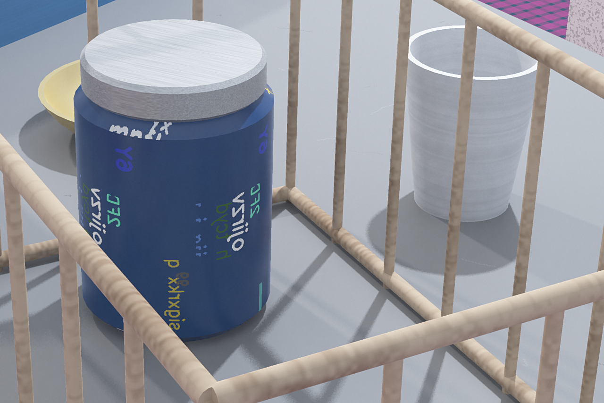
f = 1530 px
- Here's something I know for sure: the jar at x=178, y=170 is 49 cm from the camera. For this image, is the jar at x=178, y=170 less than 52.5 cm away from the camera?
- Yep
